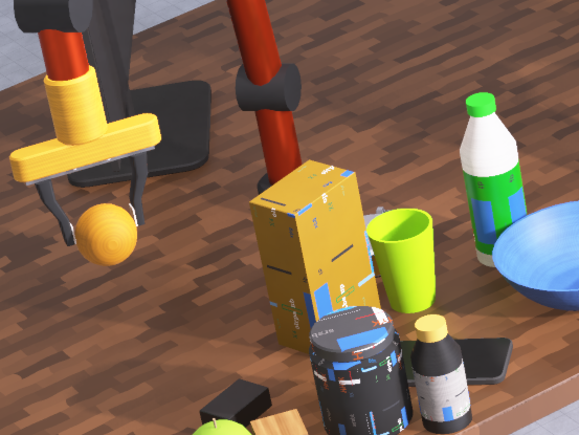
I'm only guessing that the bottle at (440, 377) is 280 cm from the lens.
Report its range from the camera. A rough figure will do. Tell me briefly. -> Depth: 290 cm.
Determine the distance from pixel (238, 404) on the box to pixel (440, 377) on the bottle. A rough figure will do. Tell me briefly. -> Close to 22 cm.
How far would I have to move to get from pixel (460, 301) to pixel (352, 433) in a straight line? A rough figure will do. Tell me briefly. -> Close to 27 cm.
